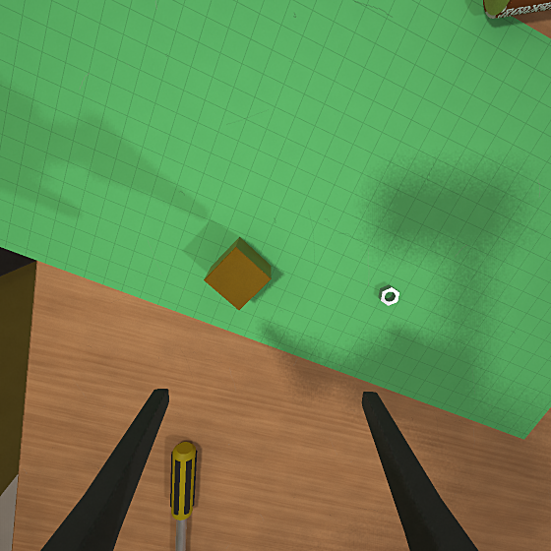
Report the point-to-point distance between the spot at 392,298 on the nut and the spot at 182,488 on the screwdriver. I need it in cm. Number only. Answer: 24.2
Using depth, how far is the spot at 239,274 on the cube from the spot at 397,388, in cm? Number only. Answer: 17.4
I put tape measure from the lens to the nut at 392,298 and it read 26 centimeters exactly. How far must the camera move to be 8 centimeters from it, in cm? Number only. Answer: 18
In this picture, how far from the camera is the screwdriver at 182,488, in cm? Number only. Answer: 29.7
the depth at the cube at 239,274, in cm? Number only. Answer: 22.2
